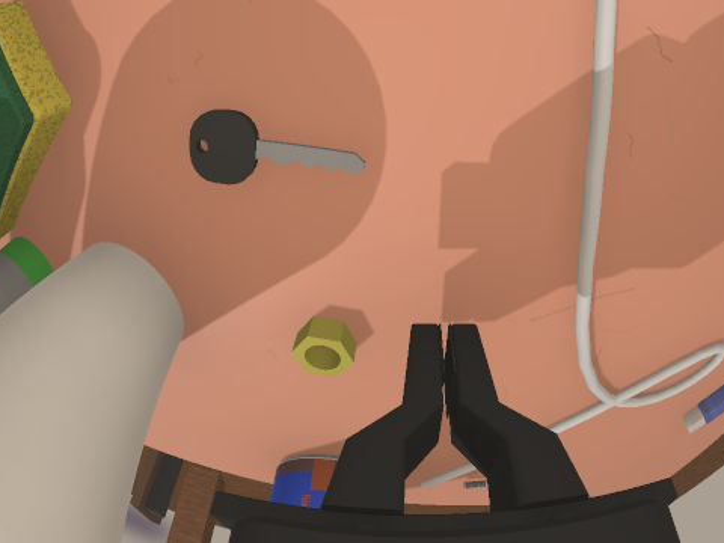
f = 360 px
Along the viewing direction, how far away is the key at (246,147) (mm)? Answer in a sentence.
The key at (246,147) sits about 90 millimeters away.
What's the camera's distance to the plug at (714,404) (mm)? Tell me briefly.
Close to 136 millimeters.
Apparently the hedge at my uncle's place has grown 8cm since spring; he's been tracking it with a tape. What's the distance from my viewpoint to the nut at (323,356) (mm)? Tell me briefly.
131 millimeters or so.
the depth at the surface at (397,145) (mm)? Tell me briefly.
Depth: 89 millimeters.
